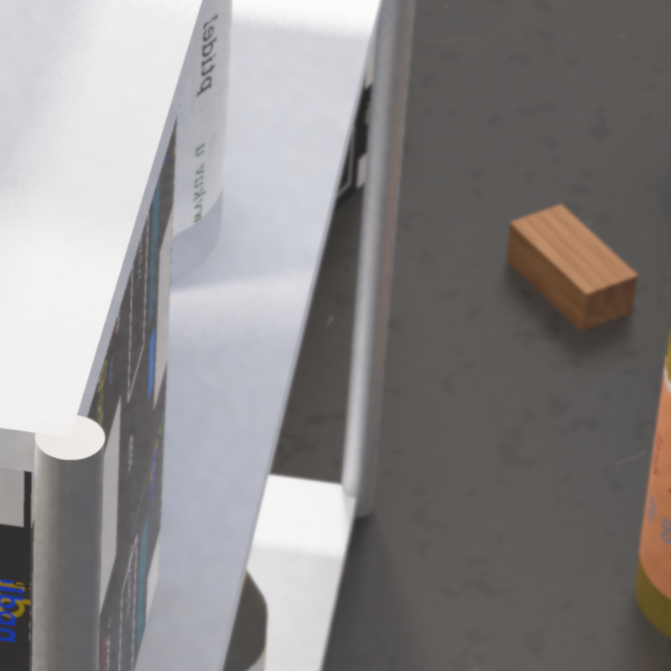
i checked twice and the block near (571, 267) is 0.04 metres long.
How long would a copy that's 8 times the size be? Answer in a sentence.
That would be 0.32 metres.

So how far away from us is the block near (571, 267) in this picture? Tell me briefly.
1.1 metres.

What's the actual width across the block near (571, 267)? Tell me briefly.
0.02 metres

